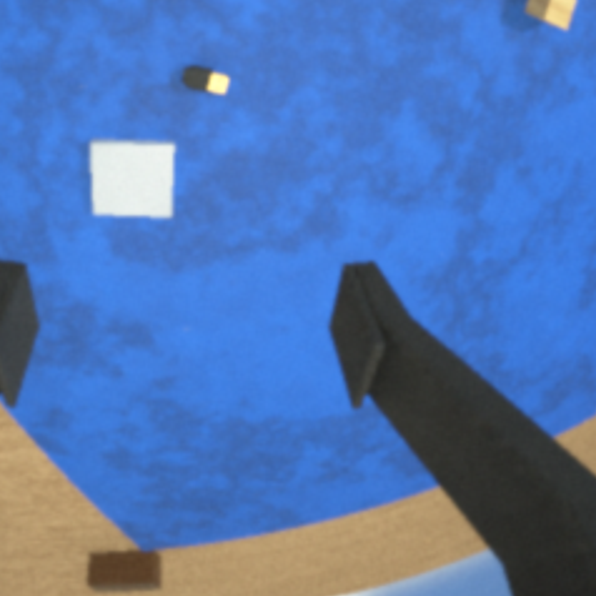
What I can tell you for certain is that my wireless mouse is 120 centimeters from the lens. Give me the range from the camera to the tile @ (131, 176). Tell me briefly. Maybe 35.5 centimeters.
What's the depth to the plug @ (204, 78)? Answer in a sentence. It's about 31.7 centimeters away.
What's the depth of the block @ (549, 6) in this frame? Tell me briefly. Roughly 32 centimeters from the viewpoint.
